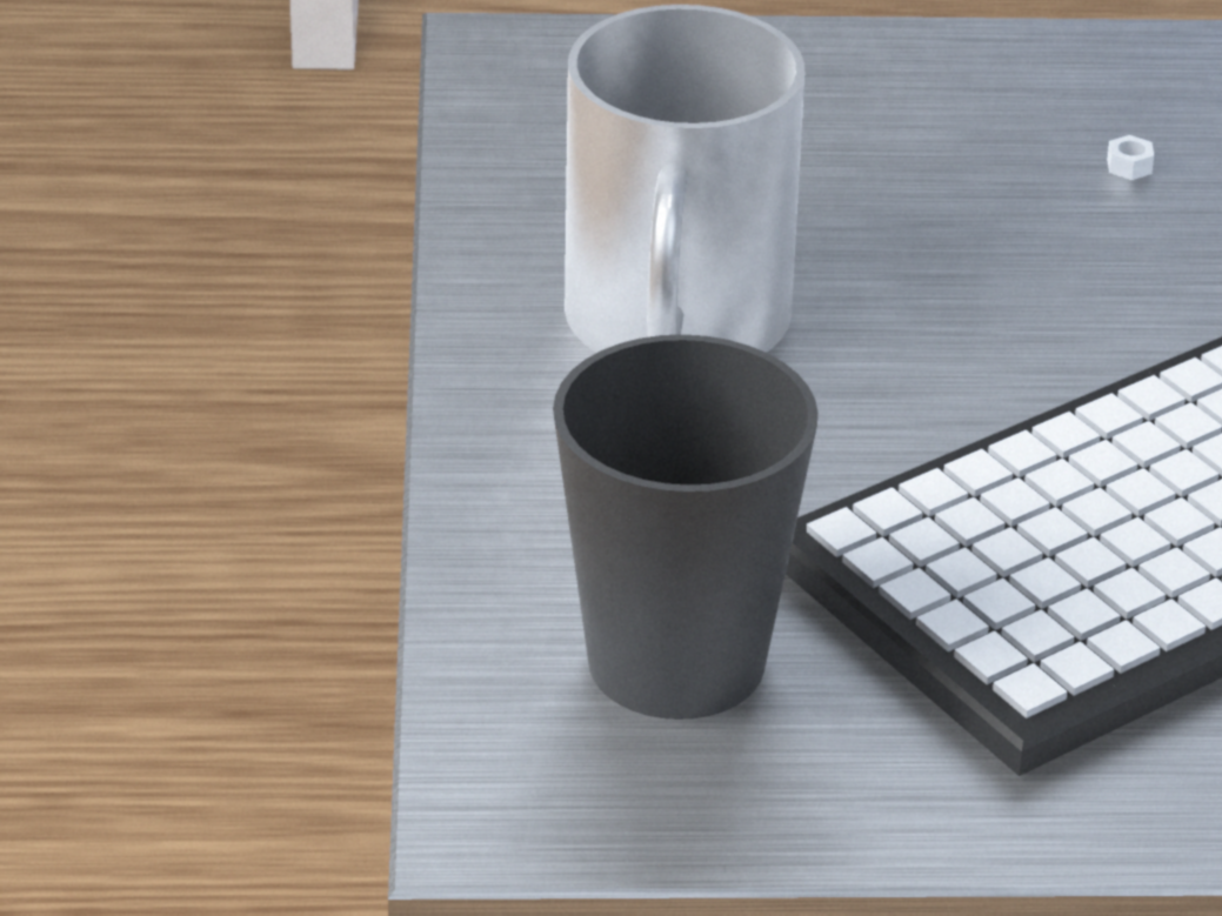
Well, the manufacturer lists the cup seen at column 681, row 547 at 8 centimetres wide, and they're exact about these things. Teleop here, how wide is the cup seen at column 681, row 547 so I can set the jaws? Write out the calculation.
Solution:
Actual size = 8.0 cm (given)
There's nothing to calculate: the width is 8.0 cm.
